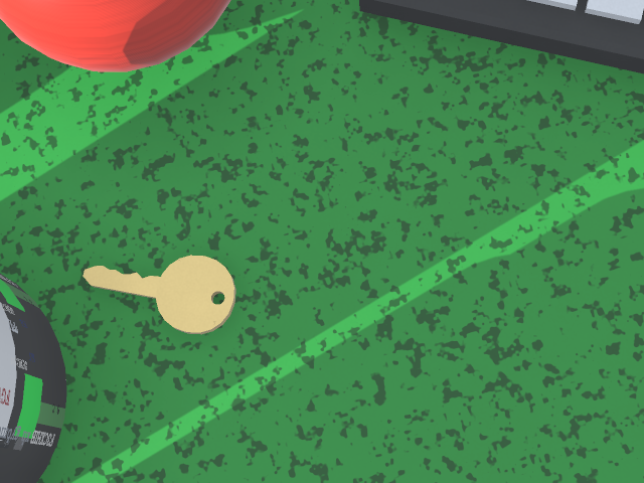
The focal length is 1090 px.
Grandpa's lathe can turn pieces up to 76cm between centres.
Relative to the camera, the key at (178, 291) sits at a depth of 32.1cm.
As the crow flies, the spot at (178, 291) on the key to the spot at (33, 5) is 9cm.
